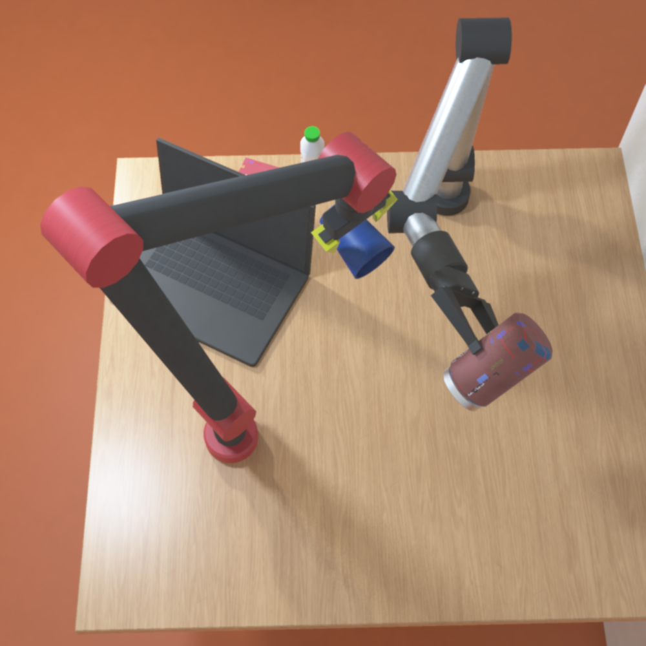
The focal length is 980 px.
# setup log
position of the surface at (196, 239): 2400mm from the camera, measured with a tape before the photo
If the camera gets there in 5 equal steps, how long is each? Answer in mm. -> 480mm
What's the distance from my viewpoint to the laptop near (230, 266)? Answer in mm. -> 2366mm
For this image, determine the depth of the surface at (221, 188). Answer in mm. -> 1378mm
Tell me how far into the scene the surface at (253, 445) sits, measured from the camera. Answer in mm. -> 2137mm
